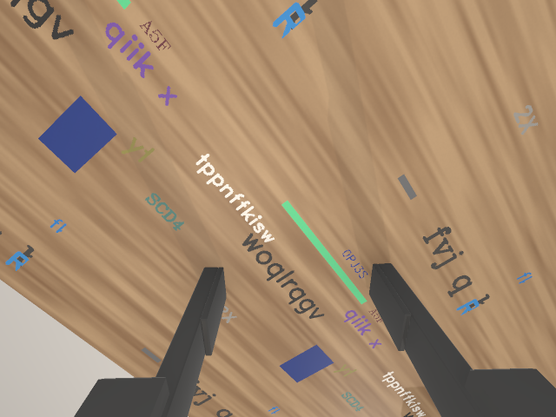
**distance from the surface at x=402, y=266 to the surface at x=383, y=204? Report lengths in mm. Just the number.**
35

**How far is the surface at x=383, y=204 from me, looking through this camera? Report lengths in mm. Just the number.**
116

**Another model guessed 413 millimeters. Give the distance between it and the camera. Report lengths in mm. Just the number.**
116

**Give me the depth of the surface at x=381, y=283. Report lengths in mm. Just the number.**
115

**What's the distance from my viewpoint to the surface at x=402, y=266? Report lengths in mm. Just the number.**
127

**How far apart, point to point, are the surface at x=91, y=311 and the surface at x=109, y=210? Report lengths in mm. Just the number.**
58

